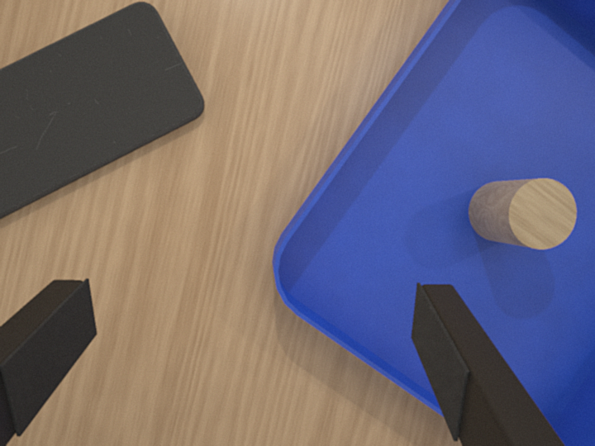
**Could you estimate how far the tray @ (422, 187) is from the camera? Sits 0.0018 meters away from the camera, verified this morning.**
I think there's been a mix-up: it looks like 0.283 meters, not 0.0018 meters.

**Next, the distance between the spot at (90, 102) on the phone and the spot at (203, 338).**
around 0.153 meters

